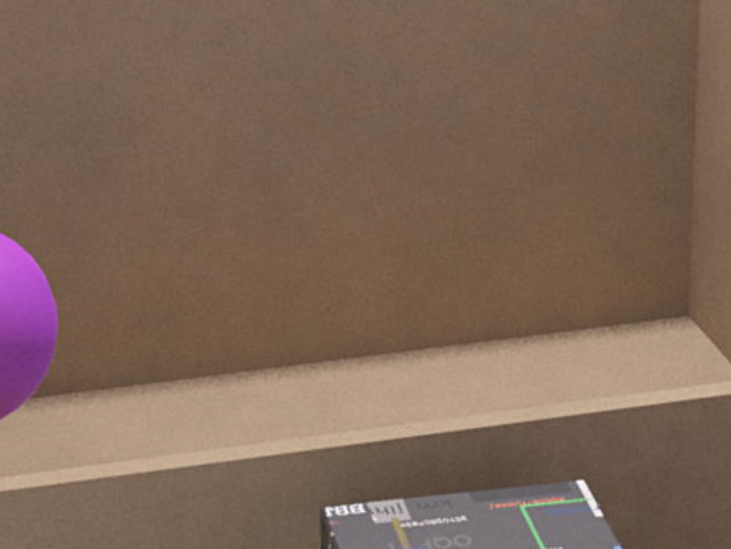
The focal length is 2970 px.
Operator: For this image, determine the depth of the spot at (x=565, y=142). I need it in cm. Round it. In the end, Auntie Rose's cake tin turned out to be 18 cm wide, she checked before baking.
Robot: The spot at (x=565, y=142) sits about 117 cm away.
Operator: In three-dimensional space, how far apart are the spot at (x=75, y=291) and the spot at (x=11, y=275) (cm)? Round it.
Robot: roughly 22 cm
